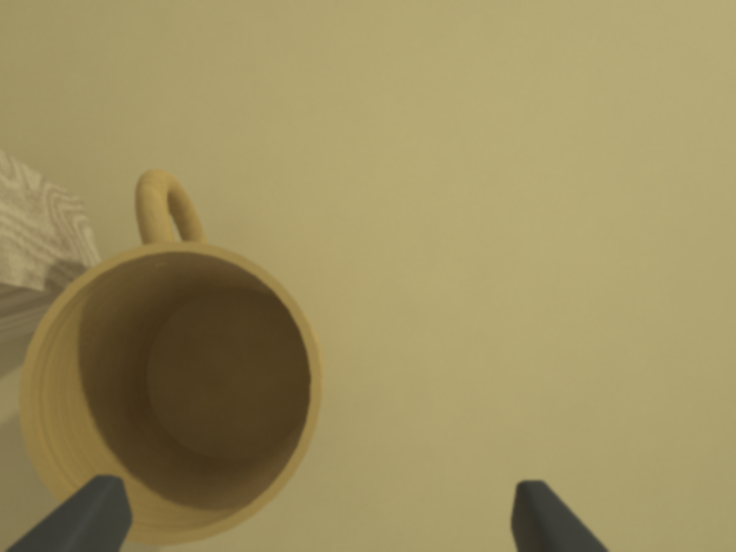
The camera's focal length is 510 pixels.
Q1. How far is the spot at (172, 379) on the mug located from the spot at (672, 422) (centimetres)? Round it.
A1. 23

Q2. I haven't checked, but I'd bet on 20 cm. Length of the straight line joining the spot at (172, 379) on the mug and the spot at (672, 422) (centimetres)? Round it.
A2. 23

